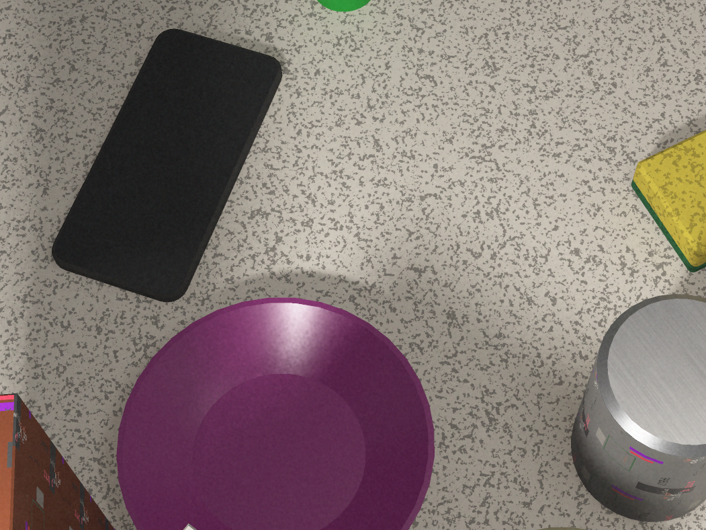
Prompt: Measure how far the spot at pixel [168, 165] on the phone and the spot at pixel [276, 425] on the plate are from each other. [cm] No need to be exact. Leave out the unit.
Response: 16

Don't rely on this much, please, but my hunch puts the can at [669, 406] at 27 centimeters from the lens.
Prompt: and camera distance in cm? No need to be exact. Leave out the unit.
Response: 59

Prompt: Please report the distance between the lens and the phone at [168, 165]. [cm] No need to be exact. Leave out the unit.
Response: 76

